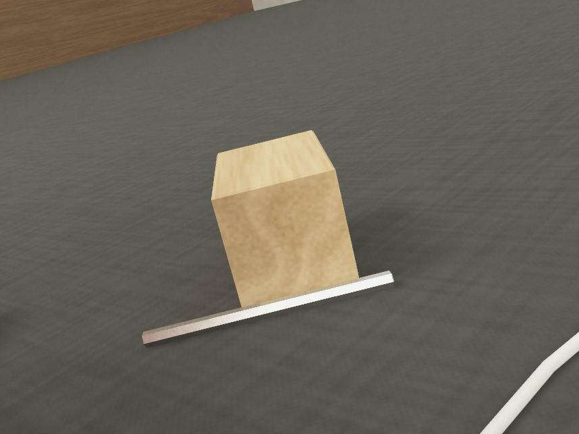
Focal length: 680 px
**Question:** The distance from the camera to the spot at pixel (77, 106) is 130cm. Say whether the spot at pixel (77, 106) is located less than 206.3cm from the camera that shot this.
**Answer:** Yes.

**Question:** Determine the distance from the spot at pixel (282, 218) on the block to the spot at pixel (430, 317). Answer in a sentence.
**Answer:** In the real scene, the spot at pixel (282, 218) on the block and the spot at pixel (430, 317) are separated by 6.7cm, point to point.

